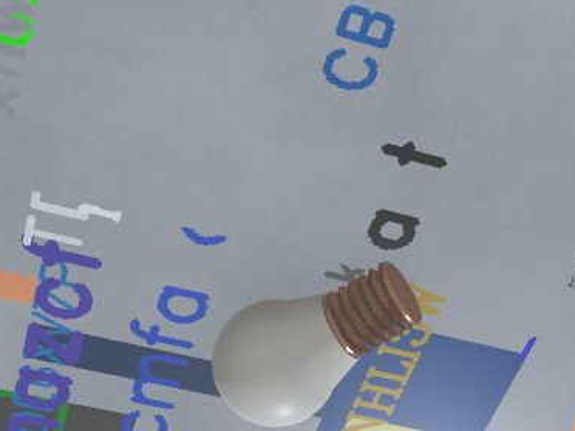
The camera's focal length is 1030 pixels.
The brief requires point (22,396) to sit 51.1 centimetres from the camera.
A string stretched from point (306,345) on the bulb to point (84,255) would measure 4.8 centimetres.
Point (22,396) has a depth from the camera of 22.1 centimetres.
